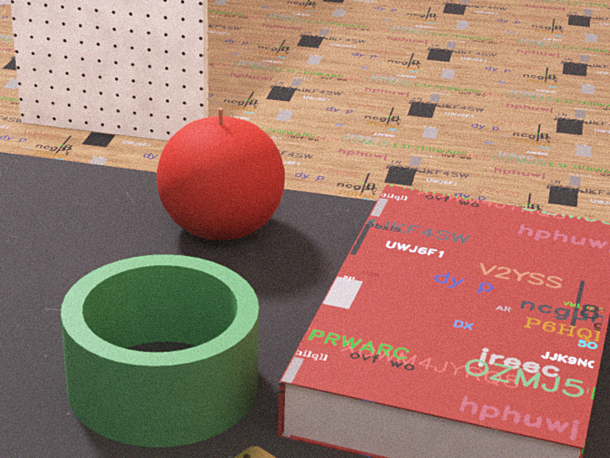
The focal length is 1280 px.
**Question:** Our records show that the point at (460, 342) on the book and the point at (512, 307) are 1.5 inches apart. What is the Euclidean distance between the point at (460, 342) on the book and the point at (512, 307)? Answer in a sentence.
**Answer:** I'll go with the given 1.5 inches.

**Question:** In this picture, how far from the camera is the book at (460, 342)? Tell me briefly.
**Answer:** 21.8 inches from the camera.

